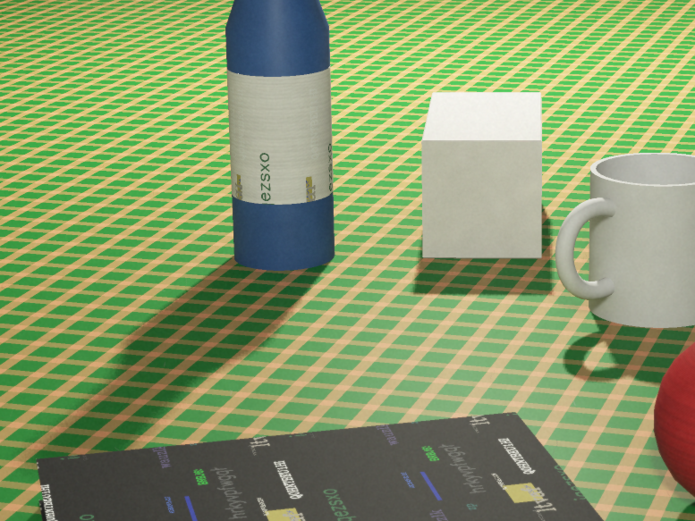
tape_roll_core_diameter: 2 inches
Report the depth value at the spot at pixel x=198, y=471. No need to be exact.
About 34 inches
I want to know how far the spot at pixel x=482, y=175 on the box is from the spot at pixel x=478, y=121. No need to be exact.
About 2 inches
